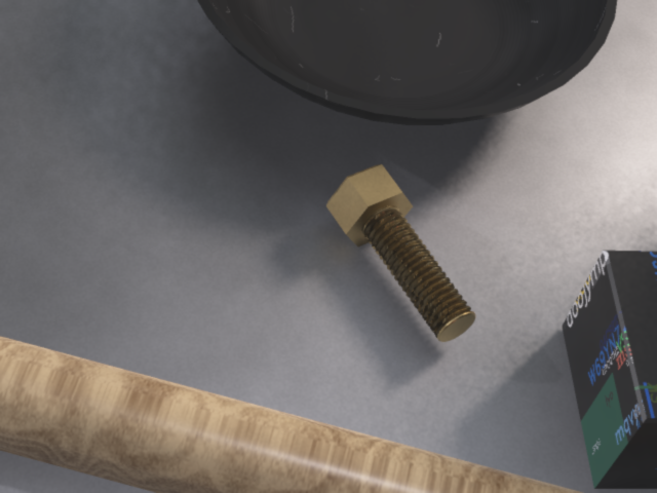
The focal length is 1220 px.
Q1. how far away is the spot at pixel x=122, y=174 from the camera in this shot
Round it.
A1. Approximately 34 cm.

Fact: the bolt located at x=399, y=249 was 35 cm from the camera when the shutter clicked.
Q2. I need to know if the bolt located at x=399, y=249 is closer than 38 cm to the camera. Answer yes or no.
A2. Yes

